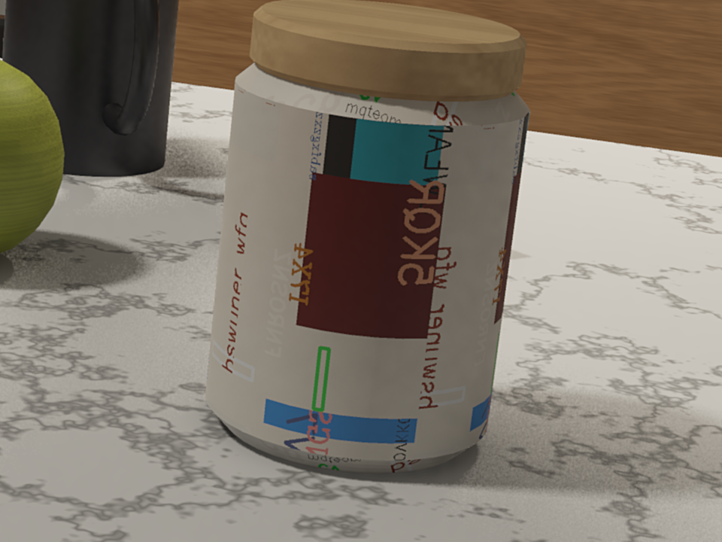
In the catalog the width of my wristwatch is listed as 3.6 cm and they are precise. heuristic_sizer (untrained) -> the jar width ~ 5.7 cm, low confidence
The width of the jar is 7.8 cm.
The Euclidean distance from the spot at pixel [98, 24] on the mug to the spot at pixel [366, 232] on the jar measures 32.9 cm.
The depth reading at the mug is 79.2 cm.
